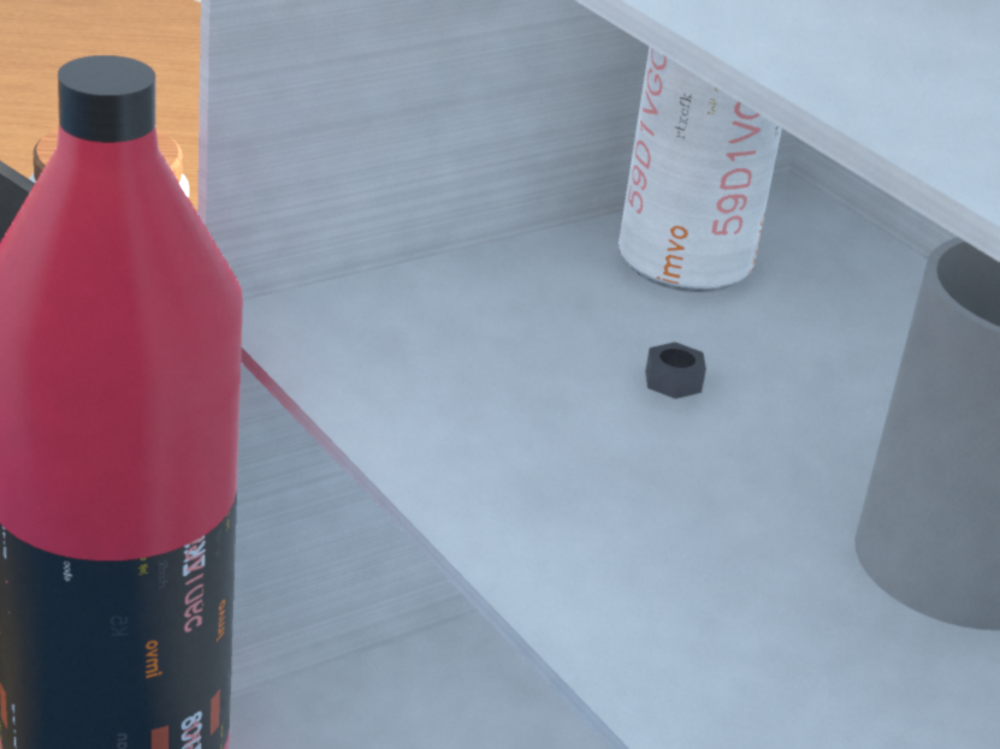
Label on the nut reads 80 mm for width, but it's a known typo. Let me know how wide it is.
~20 mm
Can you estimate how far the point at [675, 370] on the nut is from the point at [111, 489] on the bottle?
~197 mm
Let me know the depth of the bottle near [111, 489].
~626 mm
